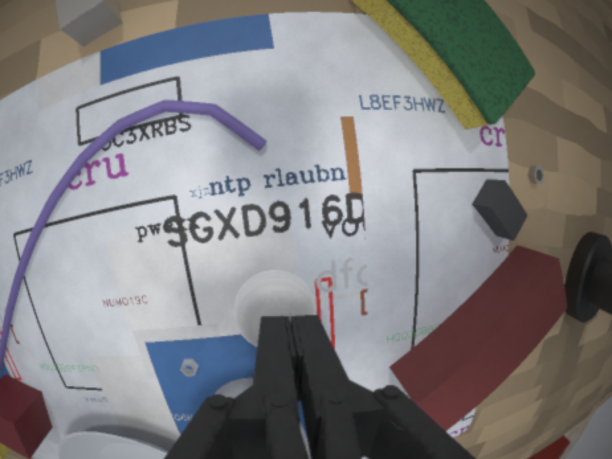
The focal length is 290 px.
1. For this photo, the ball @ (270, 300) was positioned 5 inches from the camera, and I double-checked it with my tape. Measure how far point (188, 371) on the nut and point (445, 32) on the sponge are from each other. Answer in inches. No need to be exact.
about 10 inches
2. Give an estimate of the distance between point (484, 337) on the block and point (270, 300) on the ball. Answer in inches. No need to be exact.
about 5 inches
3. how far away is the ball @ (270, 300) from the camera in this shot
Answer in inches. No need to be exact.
5 inches
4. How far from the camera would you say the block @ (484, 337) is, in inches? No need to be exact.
about 6 inches
